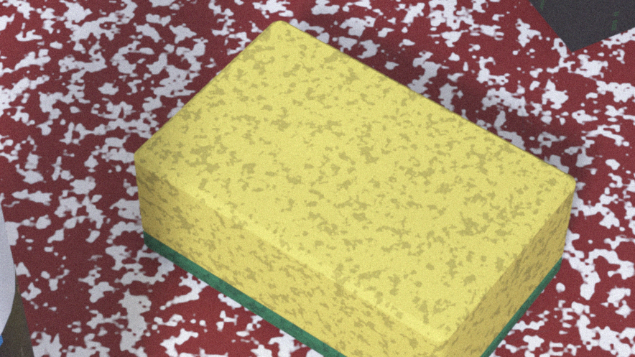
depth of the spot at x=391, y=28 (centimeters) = 56.7
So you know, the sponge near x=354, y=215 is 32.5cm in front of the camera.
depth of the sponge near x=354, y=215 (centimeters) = 32.5
